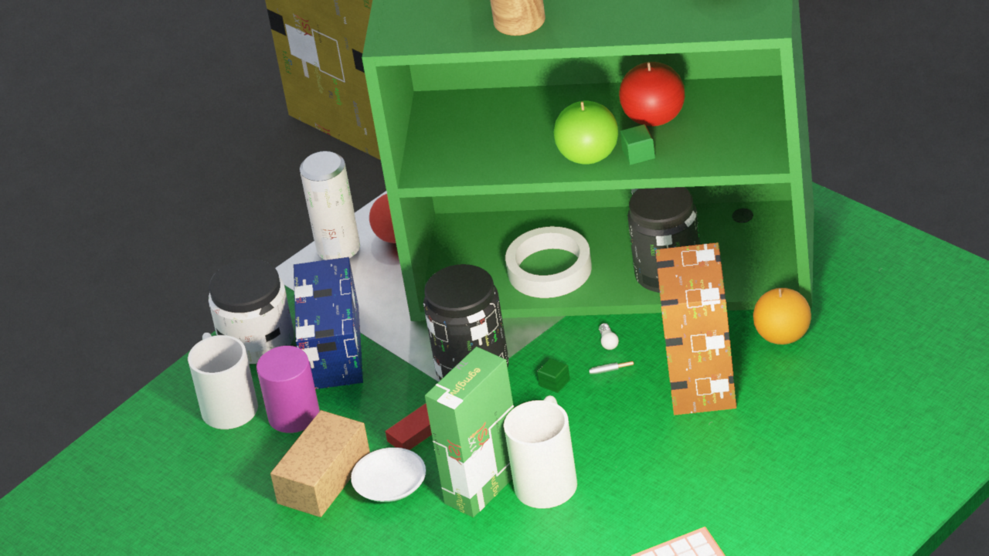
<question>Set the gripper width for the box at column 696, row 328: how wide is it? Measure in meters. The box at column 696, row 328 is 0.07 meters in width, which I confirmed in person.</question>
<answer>0.07</answer>
